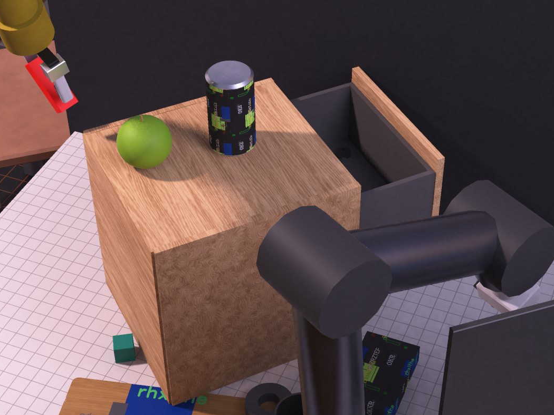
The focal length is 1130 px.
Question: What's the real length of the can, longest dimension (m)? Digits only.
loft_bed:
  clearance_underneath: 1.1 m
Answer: 0.13

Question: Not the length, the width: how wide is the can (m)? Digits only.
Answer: 0.06

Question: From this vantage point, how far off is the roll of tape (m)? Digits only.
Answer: 1.63

